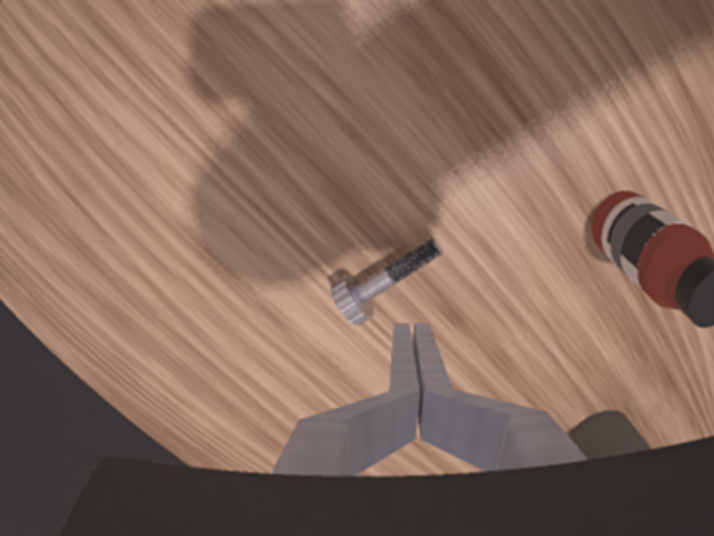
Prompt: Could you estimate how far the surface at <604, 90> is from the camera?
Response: 21.4 centimeters.

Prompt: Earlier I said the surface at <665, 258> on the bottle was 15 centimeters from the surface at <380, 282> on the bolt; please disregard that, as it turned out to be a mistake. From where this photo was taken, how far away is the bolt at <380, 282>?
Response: 24.8 centimeters.

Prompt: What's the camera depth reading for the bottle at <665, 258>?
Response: 17.6 centimeters.

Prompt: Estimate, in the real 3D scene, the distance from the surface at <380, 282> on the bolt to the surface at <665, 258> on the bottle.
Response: 14.8 centimeters.

